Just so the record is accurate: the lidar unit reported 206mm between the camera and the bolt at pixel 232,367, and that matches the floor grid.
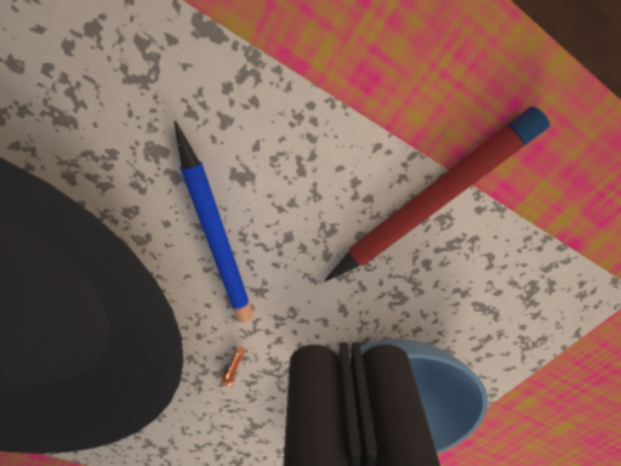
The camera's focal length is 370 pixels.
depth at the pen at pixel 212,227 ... 157mm
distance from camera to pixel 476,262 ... 179mm
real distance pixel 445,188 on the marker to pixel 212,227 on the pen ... 97mm
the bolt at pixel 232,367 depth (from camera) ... 206mm
